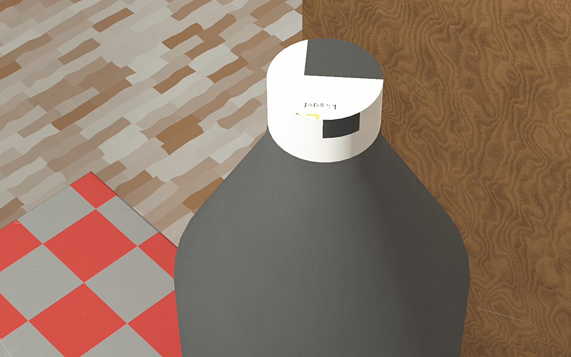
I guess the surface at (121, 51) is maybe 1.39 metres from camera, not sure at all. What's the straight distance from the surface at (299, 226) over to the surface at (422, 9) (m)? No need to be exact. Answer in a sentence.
The distance is about 0.39 metres.
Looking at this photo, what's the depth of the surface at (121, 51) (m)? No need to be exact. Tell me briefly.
About 2.14 metres from the camera.
